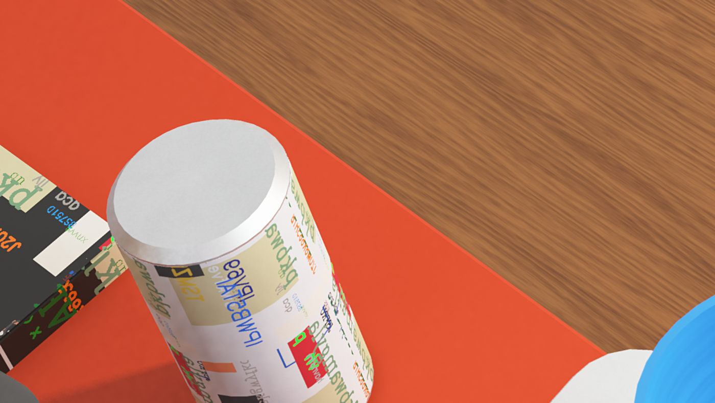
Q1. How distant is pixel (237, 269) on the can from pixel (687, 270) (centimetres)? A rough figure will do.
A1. Close to 93 centimeters.

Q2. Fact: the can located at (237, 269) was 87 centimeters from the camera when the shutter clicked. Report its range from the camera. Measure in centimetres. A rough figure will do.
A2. From what you told me, 87 centimeters.

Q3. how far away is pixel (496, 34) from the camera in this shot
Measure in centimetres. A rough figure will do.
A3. 196 centimeters from the camera.

